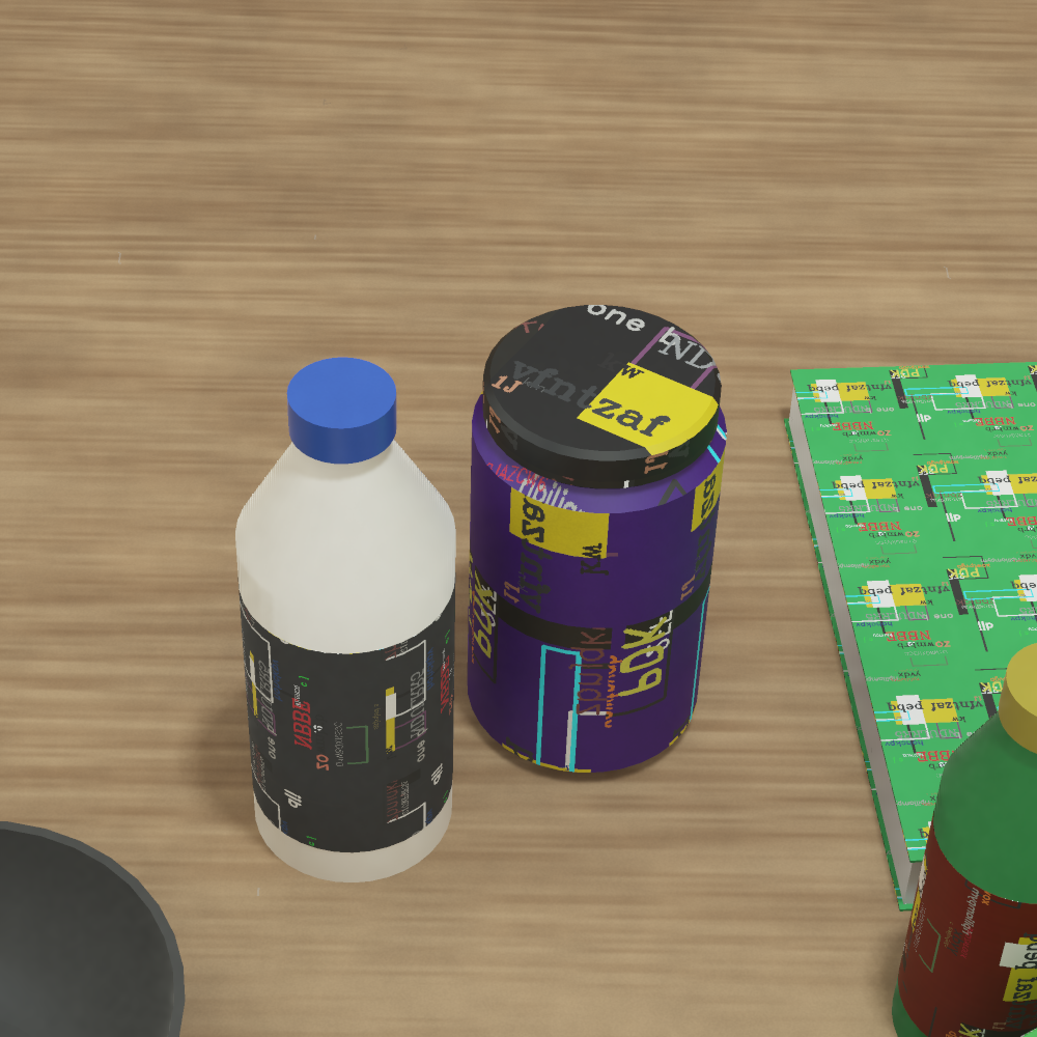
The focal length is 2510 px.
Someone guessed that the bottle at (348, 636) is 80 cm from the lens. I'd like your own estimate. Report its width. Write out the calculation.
Distance from the camera ≈ 73.4 cm
Endpoints: (241, 620), (454, 620)
Span in the image = 454 − 241 = 213 px
Real span = distance from the camera × span in the image / focal length = 73.4 × 213 / 2510 = 6.2 cm
